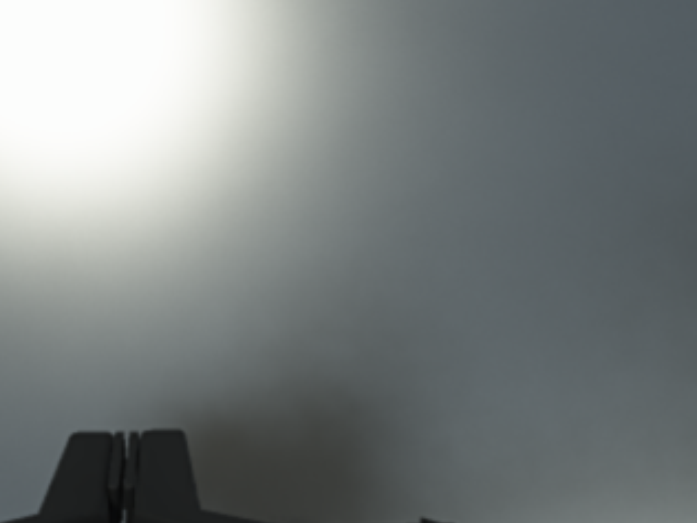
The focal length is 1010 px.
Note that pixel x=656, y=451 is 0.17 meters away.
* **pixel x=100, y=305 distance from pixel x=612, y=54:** 0.096 meters
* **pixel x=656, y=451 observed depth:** 0.17 meters
